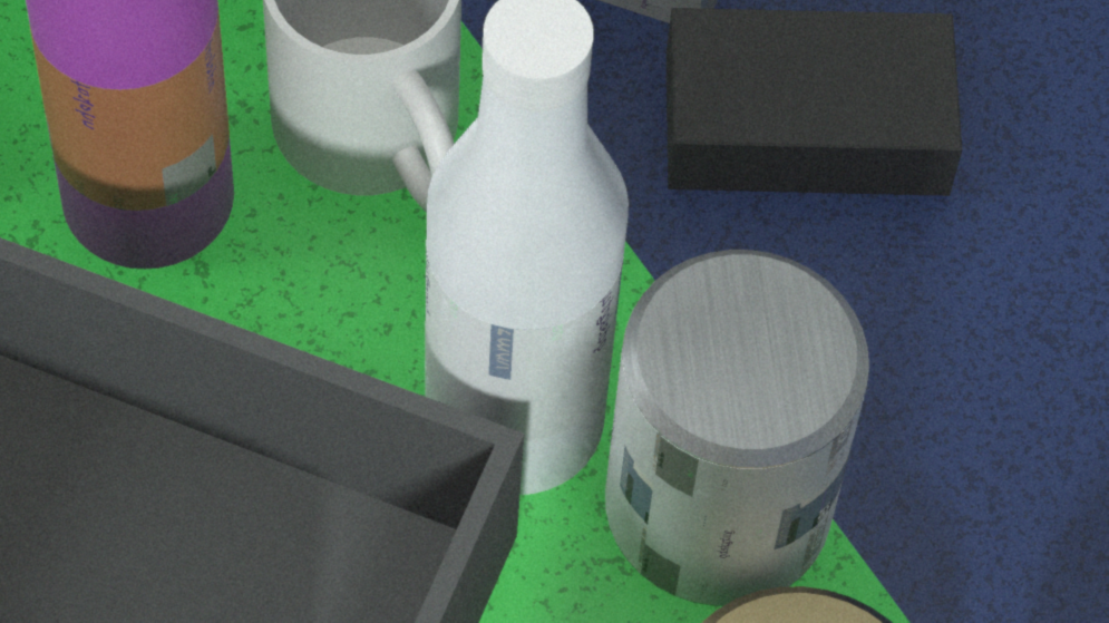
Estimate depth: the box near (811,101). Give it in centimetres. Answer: ~113.4 cm.
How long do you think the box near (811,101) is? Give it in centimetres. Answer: ~9.9 cm.
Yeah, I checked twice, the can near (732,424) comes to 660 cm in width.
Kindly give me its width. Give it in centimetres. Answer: 660 cm can't be right. It looks like about 7.2 cm.
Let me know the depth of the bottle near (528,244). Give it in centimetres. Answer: ~96.3 cm.
